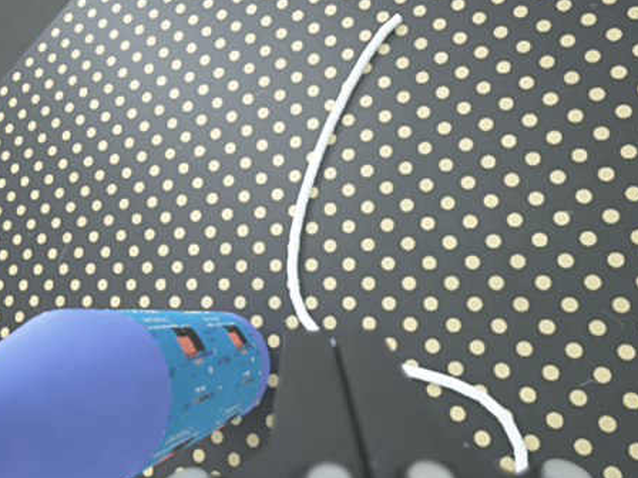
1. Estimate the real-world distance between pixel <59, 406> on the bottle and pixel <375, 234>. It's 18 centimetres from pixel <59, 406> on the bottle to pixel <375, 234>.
18 centimetres
